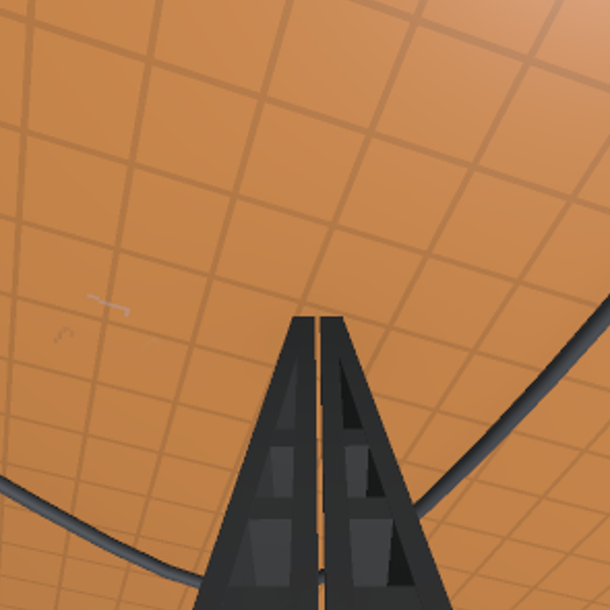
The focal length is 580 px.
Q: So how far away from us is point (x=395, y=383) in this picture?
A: Around 12cm.
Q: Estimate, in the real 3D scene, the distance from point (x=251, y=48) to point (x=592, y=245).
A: Around 6.5cm.
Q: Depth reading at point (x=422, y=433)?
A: Around 12.8cm.
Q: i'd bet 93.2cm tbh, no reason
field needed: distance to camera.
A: Around 12.8cm.
